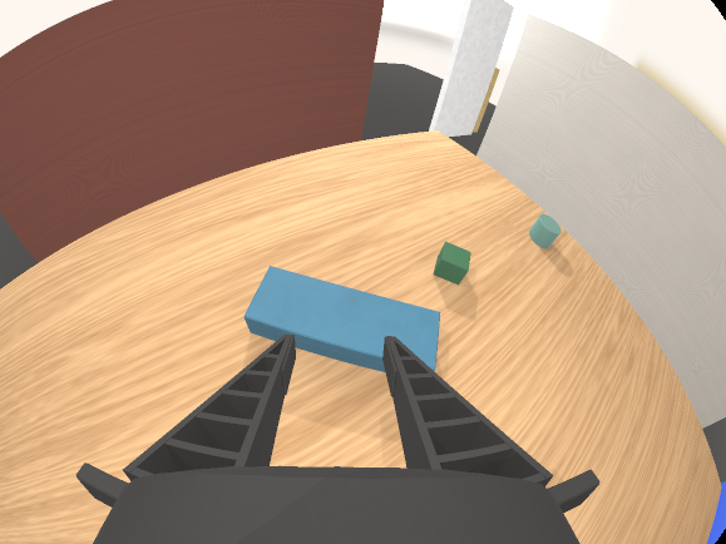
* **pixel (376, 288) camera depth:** 26 cm
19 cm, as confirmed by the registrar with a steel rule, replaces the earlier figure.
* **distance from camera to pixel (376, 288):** 19 cm
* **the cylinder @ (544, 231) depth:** 24 cm
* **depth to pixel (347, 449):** 13 cm
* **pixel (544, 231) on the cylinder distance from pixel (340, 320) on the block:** 22 cm
